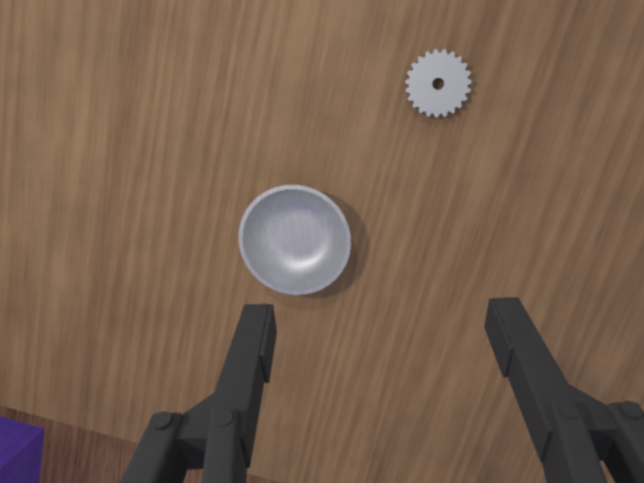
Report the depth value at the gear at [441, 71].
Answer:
~13.1 inches
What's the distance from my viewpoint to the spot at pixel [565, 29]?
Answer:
~12.7 inches
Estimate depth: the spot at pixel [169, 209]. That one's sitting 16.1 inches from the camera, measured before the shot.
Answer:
16.1 inches
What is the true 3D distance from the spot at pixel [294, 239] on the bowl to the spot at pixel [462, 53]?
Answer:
~7.6 inches
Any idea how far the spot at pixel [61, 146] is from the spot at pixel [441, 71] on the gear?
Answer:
~12.3 inches
